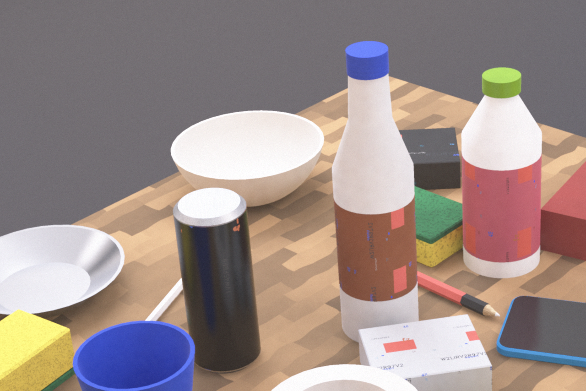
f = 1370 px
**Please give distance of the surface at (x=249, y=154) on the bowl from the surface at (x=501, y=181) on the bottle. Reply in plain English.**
Looks like 31.9 centimetres.

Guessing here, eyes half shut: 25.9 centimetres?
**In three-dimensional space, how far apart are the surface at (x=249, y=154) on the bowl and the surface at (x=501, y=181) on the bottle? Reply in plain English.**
Straight line: 31.9 centimetres.

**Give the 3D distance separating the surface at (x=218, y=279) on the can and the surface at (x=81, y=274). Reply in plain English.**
The distance is about 21.9 centimetres.

